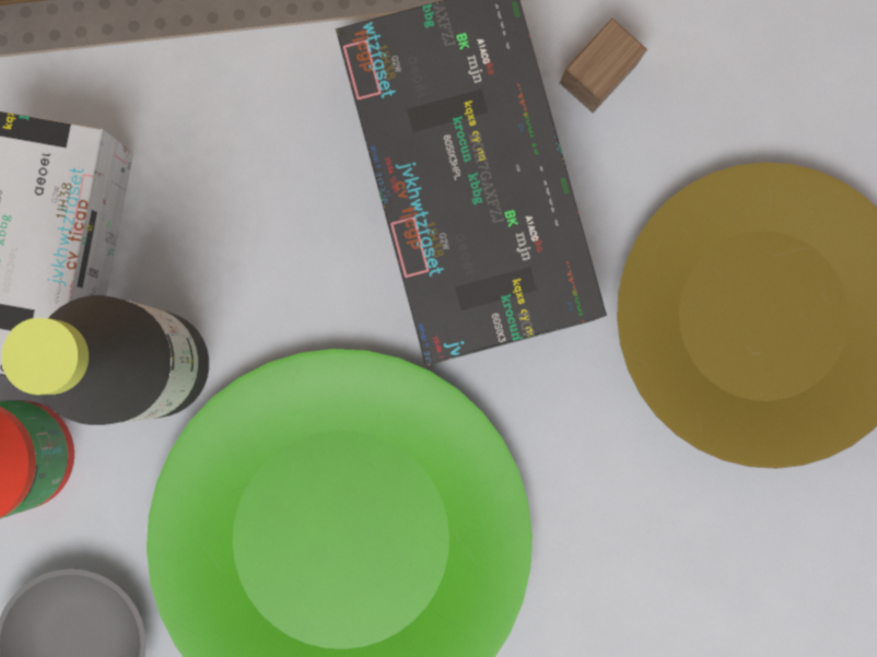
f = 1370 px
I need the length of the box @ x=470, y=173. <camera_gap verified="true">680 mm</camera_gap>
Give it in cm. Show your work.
Distance from the camera: about 68.0 cm, as given
Endpoints: (426, 5), (516, 341)
Size in the image = sqrt((516 - 426)^2 + (341 - 5)^2) = 348 px
Real size = distance from the camera * size in the image / focal length = 68.0 * 348 / 1370 = 17.3 cm
